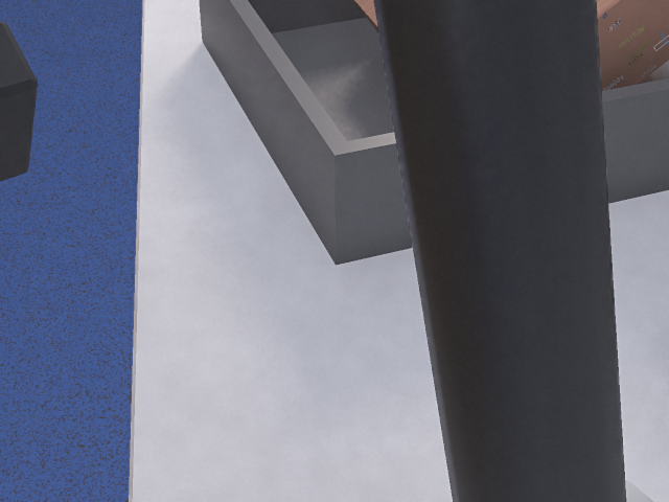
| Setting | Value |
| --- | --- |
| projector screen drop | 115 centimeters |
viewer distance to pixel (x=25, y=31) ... 299.9 centimeters
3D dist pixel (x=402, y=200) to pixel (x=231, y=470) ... 19.7 centimeters
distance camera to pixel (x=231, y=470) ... 57.3 centimeters
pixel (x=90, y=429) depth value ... 189.5 centimeters
